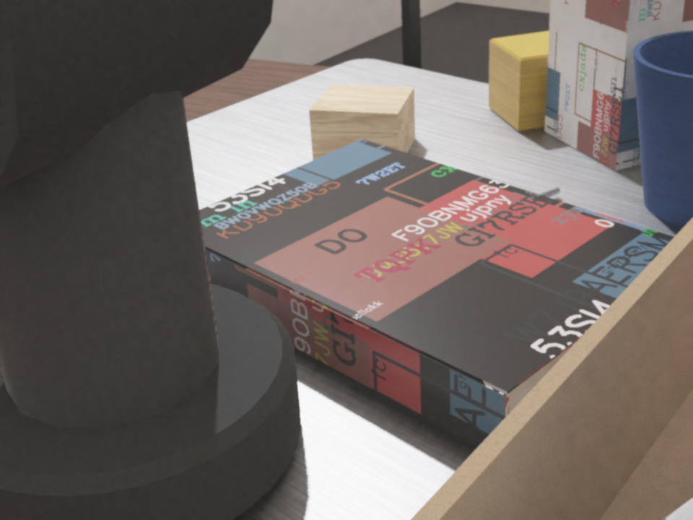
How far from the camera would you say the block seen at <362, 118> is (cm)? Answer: 53.8 cm
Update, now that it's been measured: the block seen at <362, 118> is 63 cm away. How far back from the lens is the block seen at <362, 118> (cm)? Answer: 63 cm
